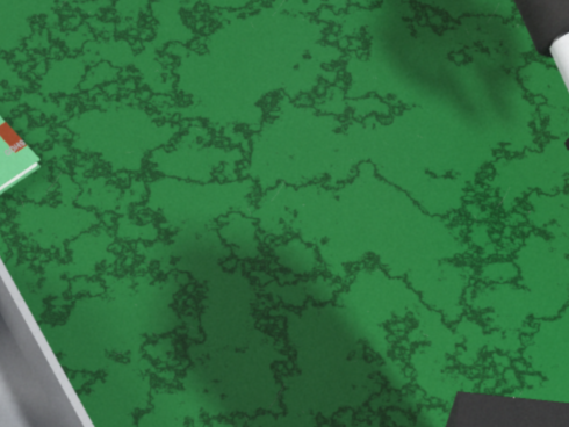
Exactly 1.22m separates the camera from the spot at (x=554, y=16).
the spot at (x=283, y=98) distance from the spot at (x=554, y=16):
0.24m
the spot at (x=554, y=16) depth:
1.22m
